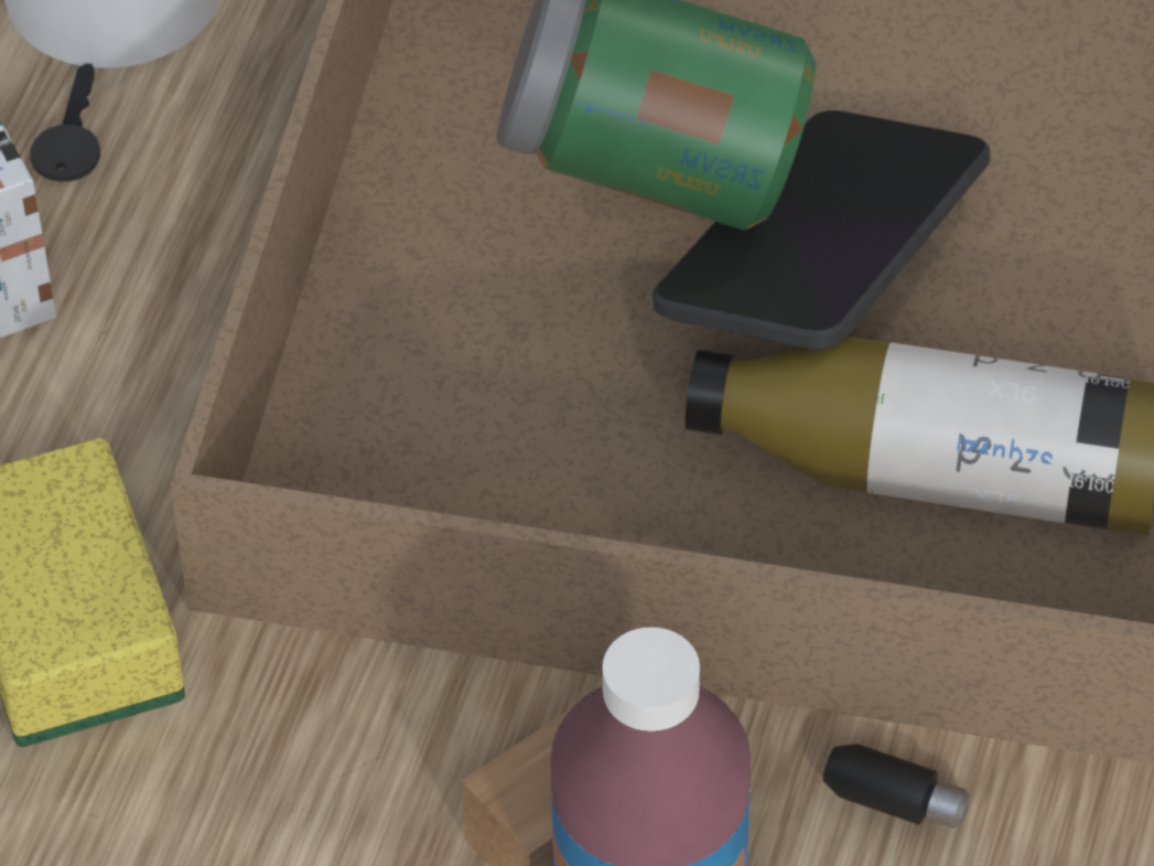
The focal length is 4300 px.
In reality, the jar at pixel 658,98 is 7 cm wide.
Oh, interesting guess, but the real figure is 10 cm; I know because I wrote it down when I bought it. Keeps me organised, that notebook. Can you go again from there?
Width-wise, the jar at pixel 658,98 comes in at 10 cm.
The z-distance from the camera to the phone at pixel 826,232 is 219 cm.
